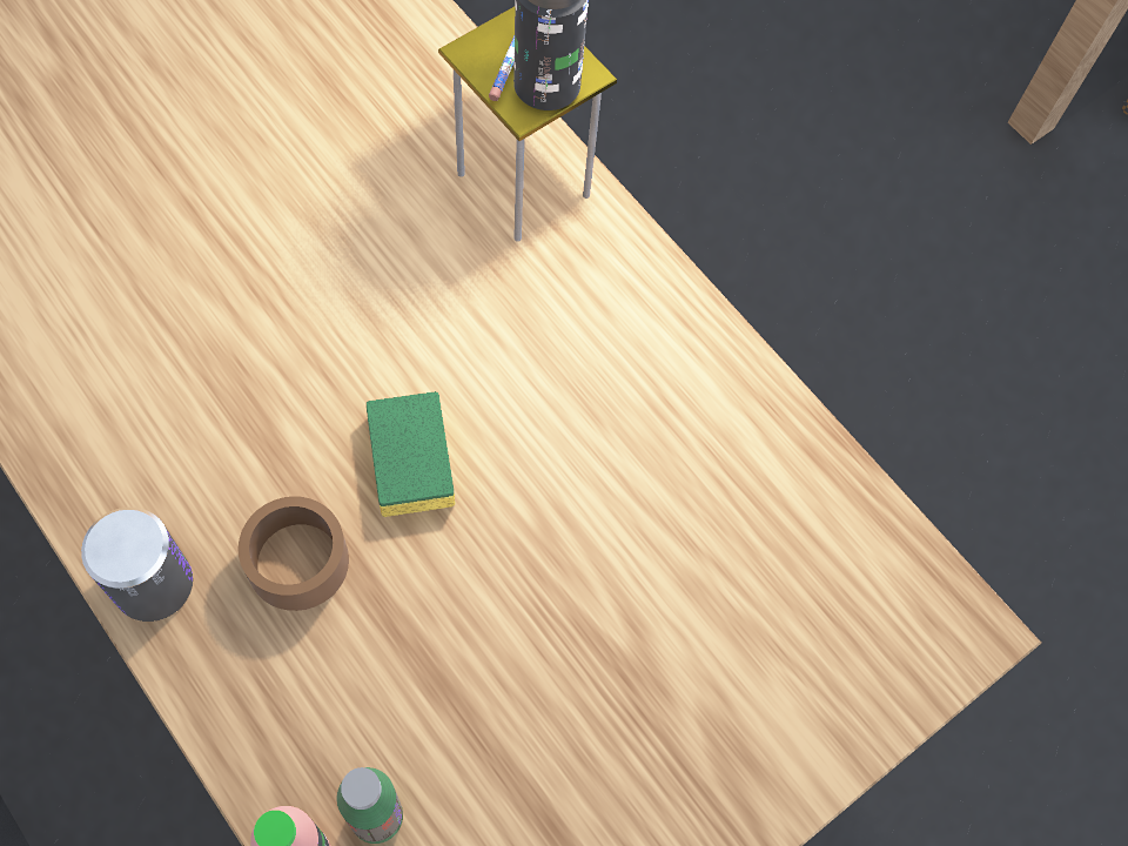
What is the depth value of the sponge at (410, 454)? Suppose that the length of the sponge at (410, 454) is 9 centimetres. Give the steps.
Physical size ~ 9.0 cm (as stated)
Endpoints: (401, 396), (418, 512)
Size in the image = sqrt((418 - 401)**2 + (512 - 396)**2) = 117 px
Focal length ~ 1310 px
Distance from the camera = focal length * physical size / size in the image = 1310 * 9.0 / 117 = 100.8 cm
